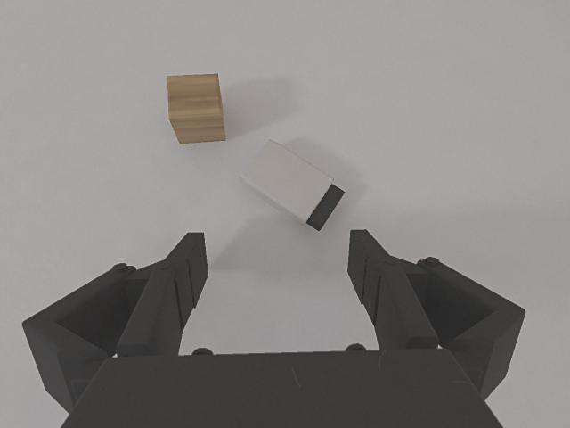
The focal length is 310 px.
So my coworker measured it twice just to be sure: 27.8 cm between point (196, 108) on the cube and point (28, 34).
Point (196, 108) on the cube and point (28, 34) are 27.8 cm apart.
